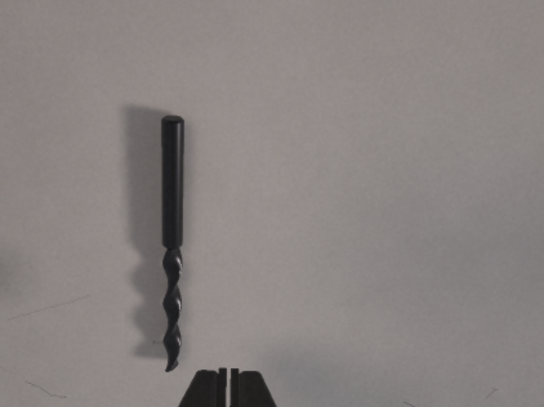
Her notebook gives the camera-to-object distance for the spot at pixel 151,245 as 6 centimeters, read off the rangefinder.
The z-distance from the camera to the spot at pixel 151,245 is 6 centimeters.
